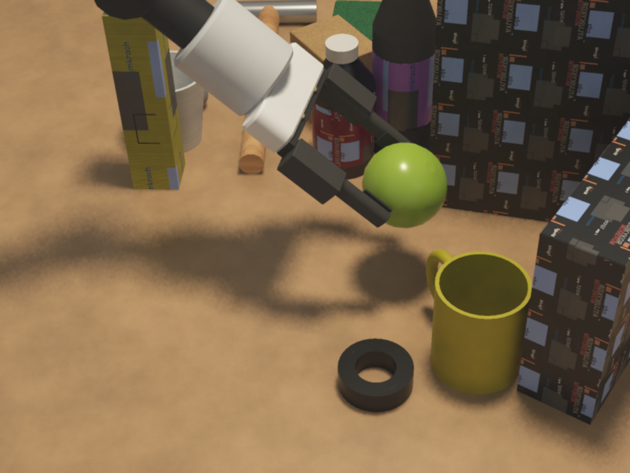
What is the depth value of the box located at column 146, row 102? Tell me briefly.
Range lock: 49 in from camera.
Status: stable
Depth: 49 in.
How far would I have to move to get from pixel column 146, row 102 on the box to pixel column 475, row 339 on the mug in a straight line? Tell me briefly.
Straight line: 19.1 in.
